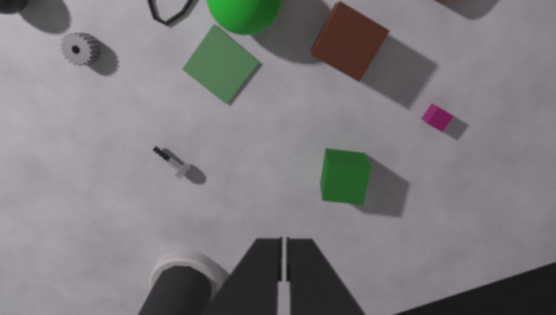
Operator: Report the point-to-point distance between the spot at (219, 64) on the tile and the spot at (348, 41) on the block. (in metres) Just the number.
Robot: 0.134
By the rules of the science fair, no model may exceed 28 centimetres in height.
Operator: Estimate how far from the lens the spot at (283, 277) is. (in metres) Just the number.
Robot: 0.473
